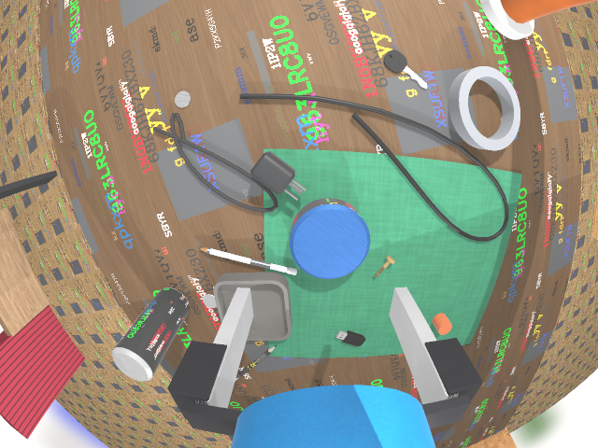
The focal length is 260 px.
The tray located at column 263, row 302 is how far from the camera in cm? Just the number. 32.9
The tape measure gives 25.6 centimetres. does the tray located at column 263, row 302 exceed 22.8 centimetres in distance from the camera yes
